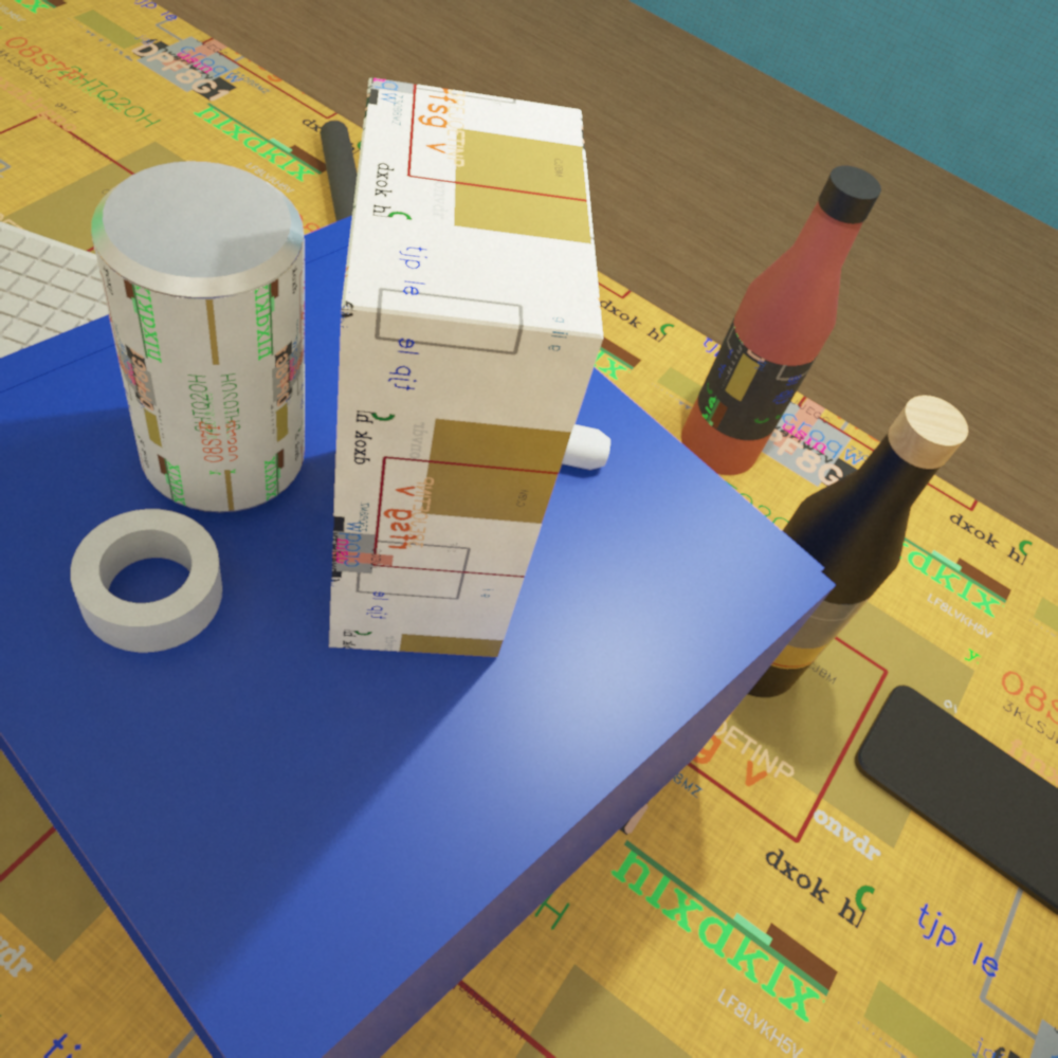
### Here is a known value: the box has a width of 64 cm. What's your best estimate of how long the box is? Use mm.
around 195 mm

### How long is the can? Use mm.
Roughly 130 mm.

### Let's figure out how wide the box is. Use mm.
About 64 mm, going by the photo. Is 64 cm a typo?

